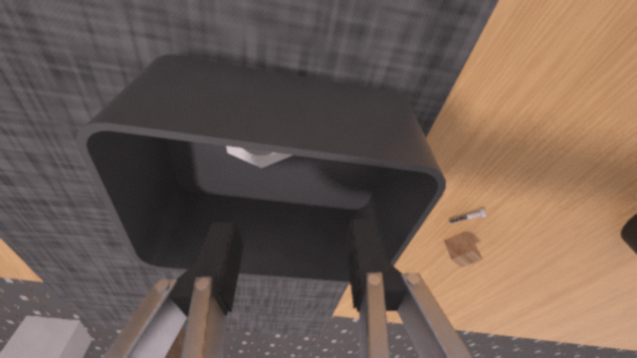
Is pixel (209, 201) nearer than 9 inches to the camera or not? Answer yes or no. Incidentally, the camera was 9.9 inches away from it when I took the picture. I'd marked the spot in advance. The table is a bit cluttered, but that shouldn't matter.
No.
